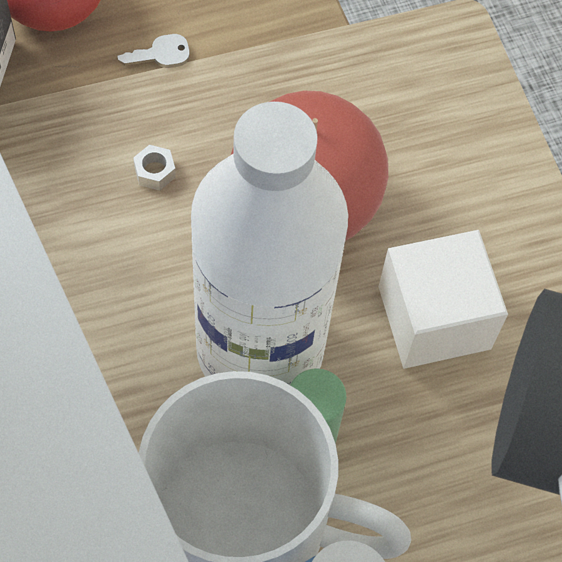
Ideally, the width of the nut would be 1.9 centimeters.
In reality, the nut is 2 centimeters wide.
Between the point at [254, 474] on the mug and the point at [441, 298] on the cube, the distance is 12 centimeters.
